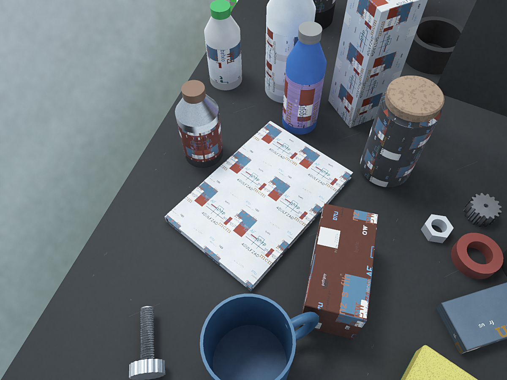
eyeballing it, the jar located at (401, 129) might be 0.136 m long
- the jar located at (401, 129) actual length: 0.158 m
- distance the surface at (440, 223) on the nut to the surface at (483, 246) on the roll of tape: 0.059 m
